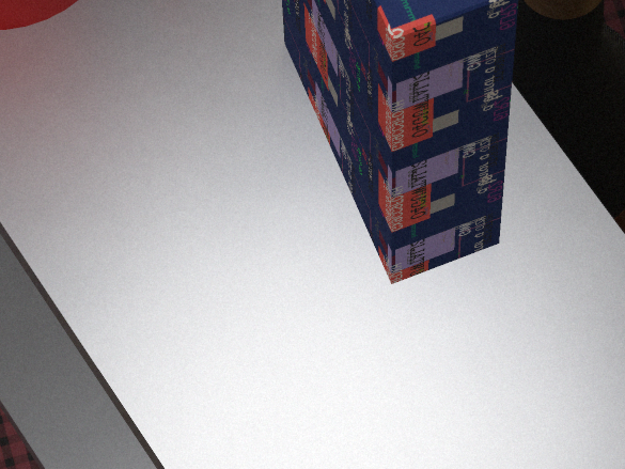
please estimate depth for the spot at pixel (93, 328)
104.7cm
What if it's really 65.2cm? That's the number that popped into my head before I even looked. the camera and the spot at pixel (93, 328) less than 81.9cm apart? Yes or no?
no
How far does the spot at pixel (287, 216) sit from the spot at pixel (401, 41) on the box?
17.3cm
